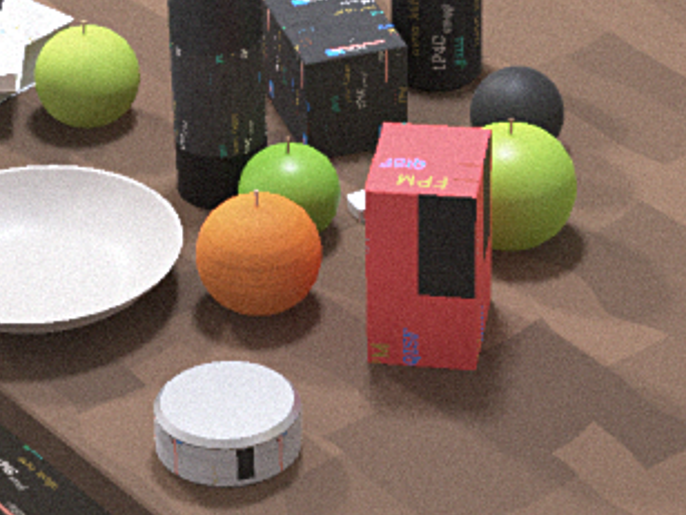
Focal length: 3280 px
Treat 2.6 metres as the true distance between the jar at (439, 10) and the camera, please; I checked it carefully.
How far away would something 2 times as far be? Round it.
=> 5.2 metres.
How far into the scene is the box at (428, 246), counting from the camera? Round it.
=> About 2.3 metres.
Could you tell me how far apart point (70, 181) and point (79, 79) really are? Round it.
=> About 0.1 metres.
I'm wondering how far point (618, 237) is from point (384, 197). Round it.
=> About 0.3 metres.
